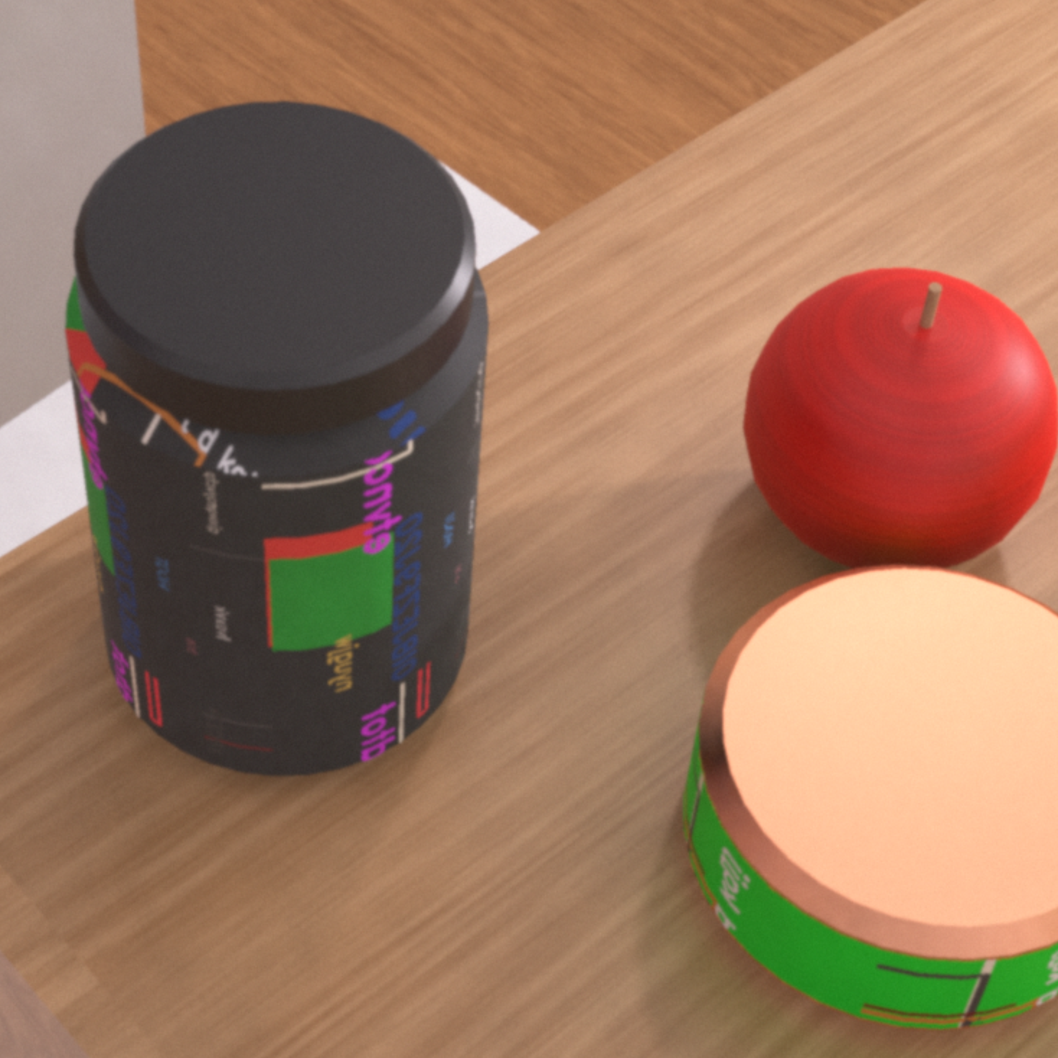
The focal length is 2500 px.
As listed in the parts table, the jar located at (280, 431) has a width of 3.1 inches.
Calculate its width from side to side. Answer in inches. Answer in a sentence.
For the jar located at (280, 431), the width is 3.1 inches.
